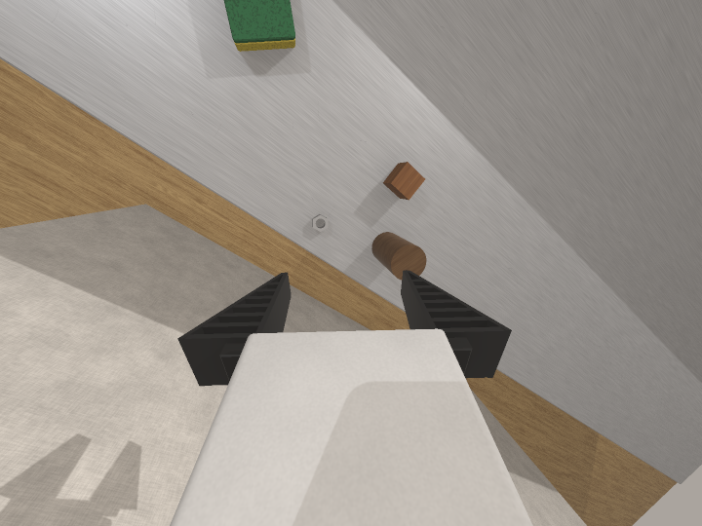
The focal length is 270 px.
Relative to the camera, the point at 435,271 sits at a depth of 16.2 inches.
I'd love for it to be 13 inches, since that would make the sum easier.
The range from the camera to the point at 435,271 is 16.2 inches.
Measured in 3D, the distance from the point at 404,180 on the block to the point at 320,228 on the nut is 4.8 inches.
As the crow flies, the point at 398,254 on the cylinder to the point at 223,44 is 11.4 inches.
